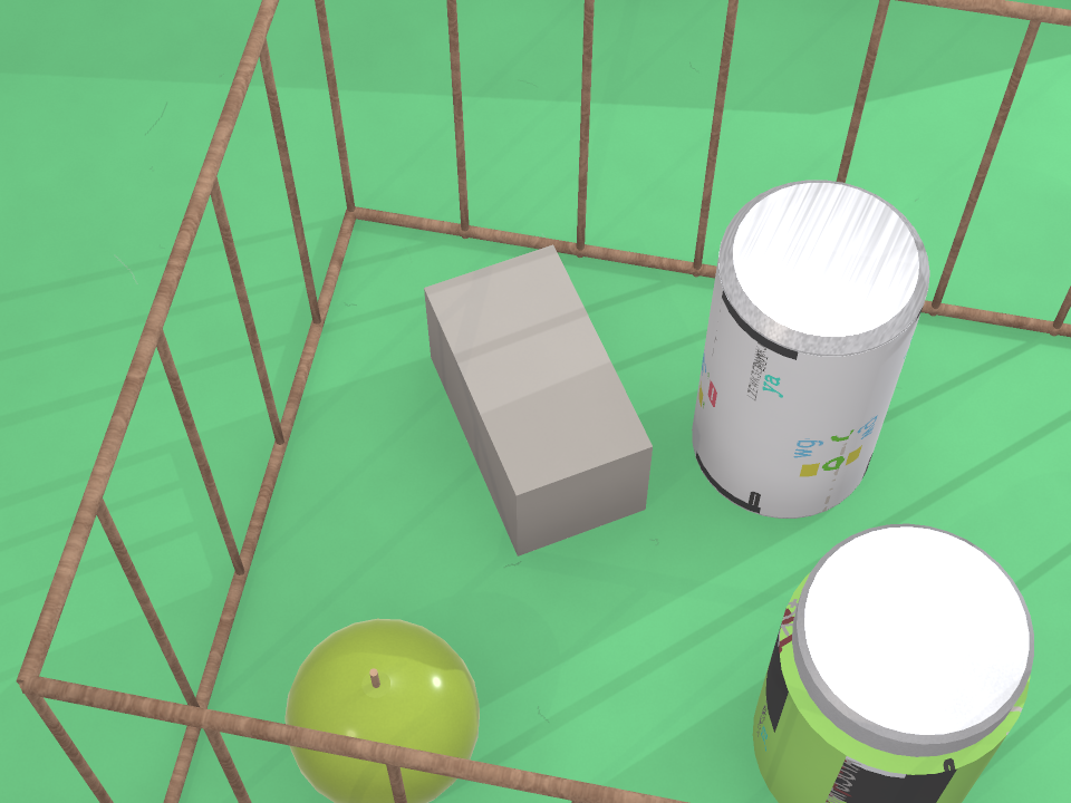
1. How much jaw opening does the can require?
Probably around 64 mm.
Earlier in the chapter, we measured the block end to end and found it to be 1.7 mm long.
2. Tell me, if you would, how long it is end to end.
That 1.7 mm doesn't fit this picture. I'd estimate 101 mm.
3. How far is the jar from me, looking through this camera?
Depth: 519 mm.
